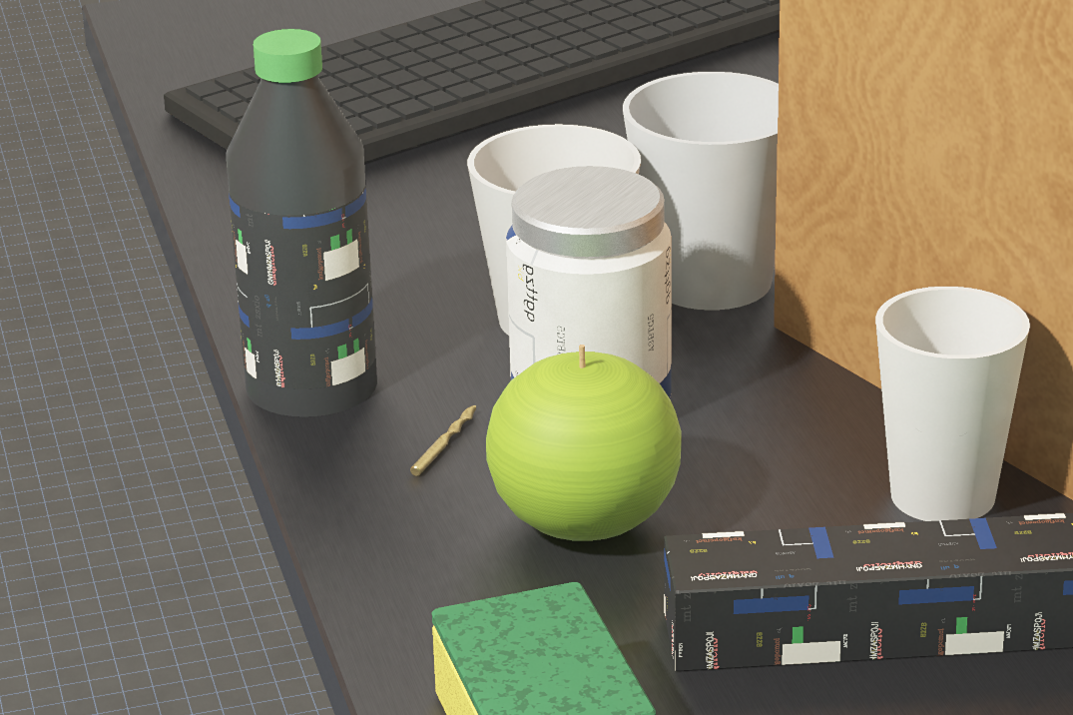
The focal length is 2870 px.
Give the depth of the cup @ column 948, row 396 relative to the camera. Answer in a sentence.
The cup @ column 948, row 396 sits about 48 in away.
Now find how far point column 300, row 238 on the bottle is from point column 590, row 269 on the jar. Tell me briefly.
Approximately 5 in.
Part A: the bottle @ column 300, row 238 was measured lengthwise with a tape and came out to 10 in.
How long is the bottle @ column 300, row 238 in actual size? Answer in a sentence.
No need to estimate: it's 10 in.
